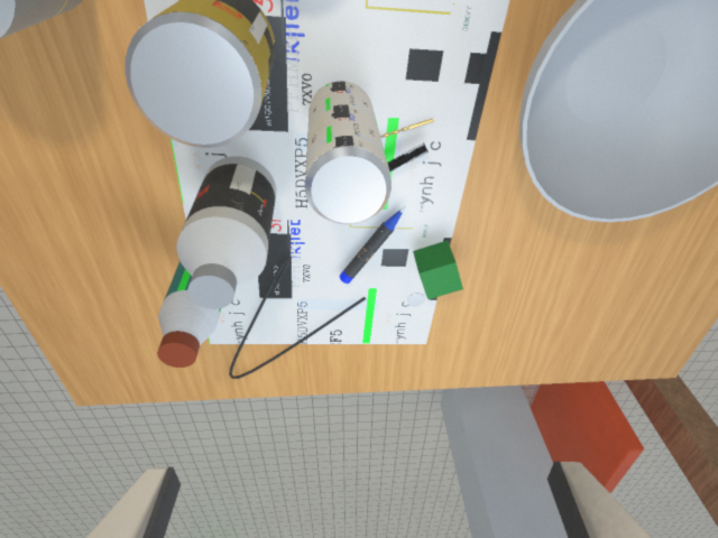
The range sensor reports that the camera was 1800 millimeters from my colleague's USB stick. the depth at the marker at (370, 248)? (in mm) 451 millimeters
